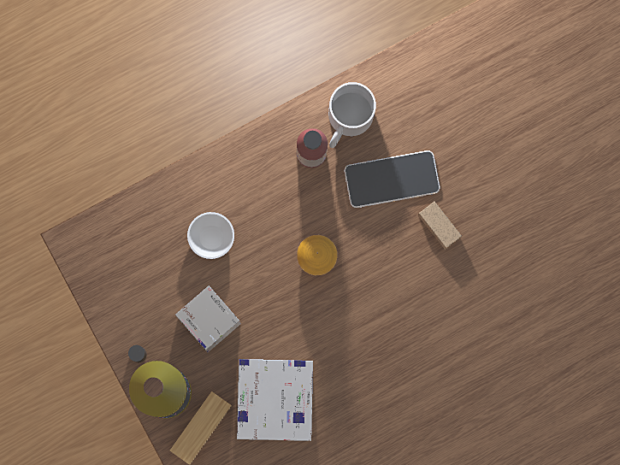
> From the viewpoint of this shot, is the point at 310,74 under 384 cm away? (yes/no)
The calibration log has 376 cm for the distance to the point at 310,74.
yes
